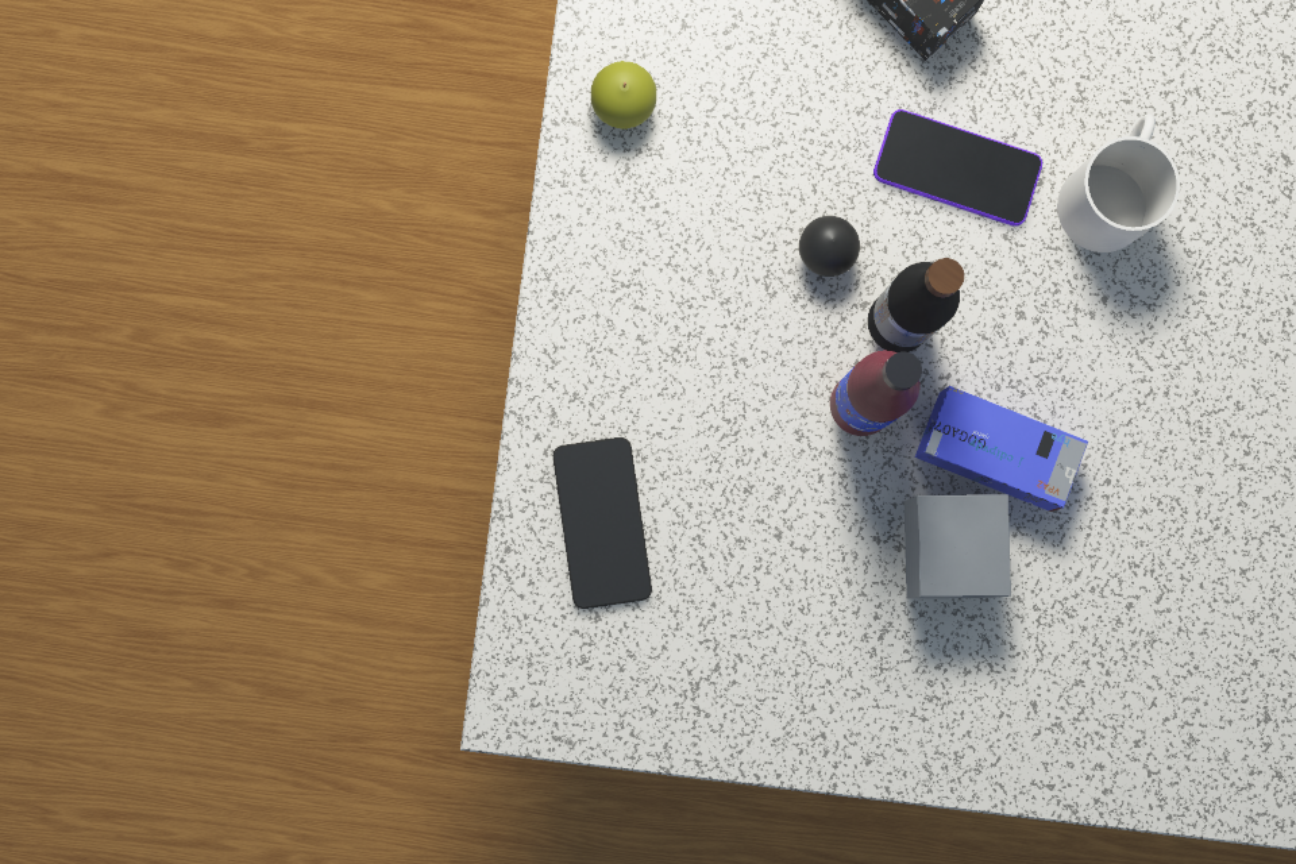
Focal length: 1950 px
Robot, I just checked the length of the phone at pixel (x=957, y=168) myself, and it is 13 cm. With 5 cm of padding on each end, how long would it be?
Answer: 23 cm
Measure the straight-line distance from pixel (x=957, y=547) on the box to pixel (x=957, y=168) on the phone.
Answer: 32 cm
